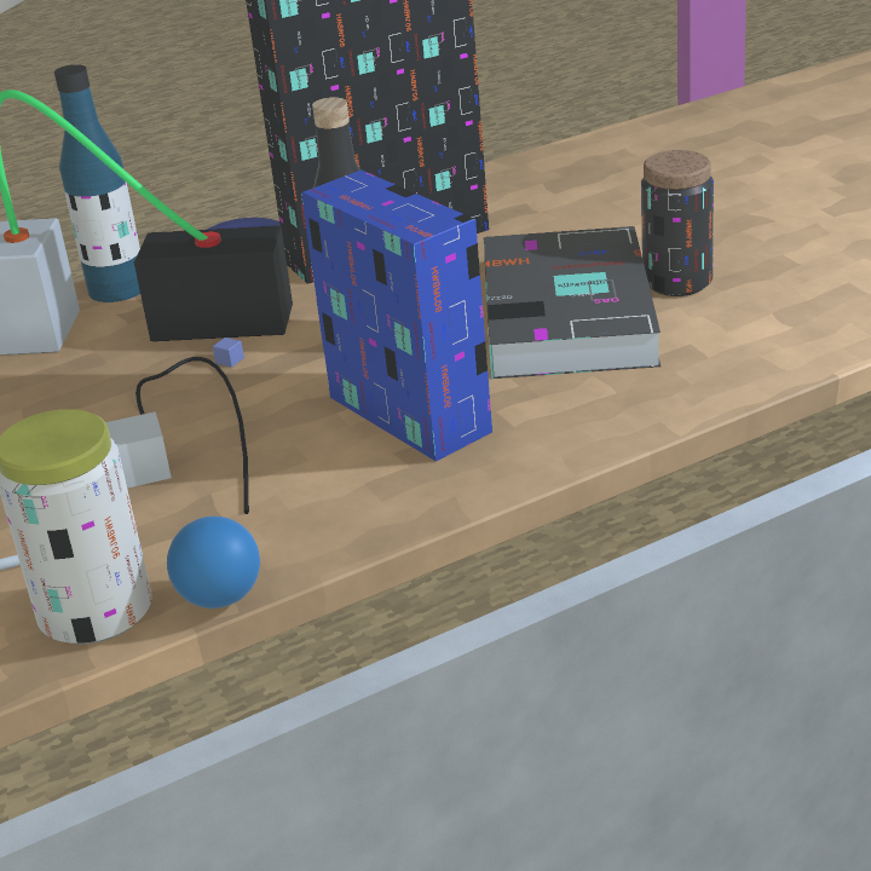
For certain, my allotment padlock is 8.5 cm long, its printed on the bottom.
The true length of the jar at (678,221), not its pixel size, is 14 cm.
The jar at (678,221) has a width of 7 cm.
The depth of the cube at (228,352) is 144 cm.
